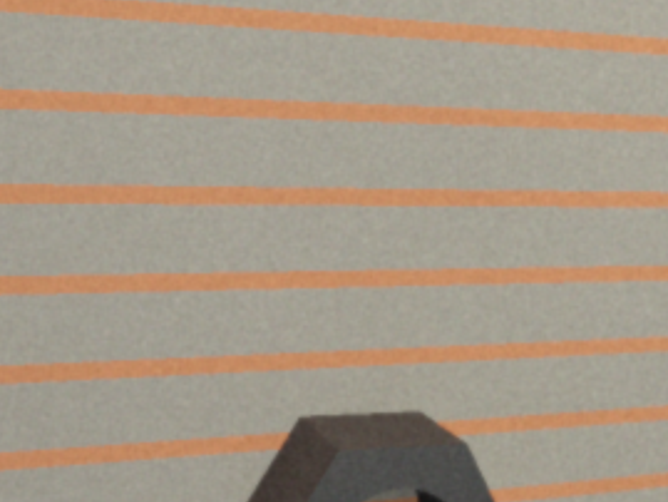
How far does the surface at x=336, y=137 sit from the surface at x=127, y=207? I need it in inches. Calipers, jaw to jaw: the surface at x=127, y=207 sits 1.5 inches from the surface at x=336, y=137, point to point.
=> It comes to 1.5 inches.
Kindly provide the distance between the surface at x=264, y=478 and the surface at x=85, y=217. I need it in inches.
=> Straight line: 2.2 inches.
